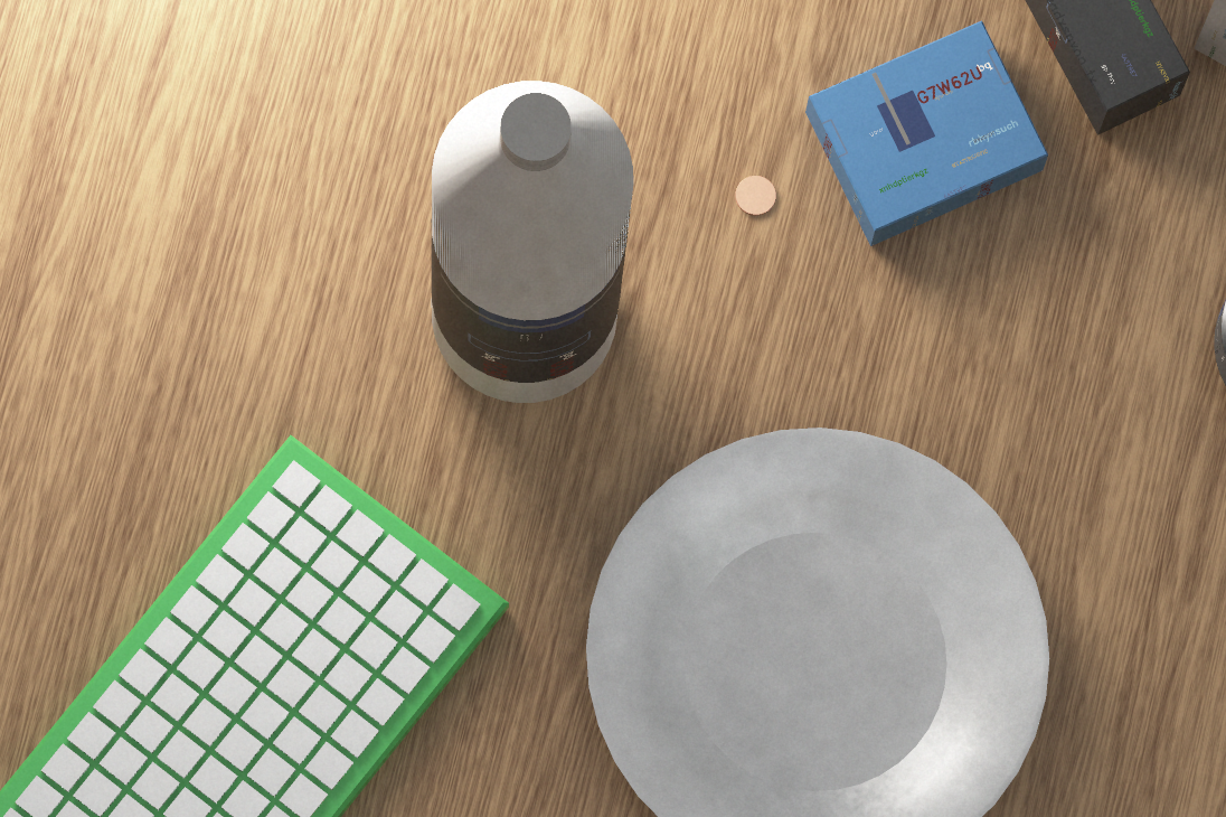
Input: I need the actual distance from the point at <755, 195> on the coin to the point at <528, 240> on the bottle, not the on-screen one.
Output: 0.9 feet
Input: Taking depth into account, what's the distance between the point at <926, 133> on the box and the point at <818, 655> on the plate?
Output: 0.8 feet
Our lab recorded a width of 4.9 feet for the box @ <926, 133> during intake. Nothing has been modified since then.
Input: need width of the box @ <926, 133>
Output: It looks closer to 0.3 feet, so I'd double-check that 4.9 feet.
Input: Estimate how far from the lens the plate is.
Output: 9.1 feet
